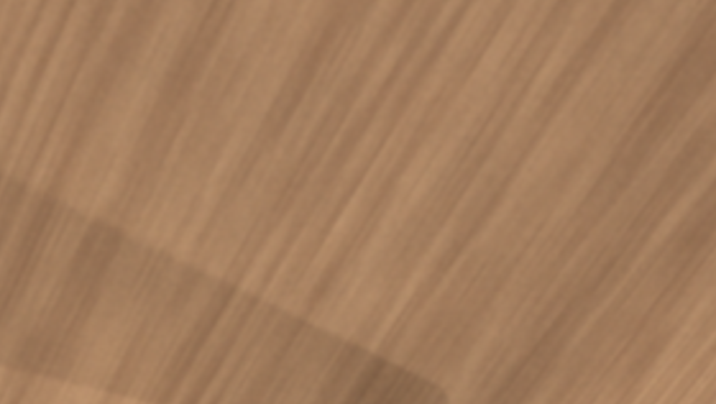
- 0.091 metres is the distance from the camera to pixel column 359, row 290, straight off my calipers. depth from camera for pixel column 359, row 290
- 0.091 metres
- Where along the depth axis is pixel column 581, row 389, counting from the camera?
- 0.096 metres
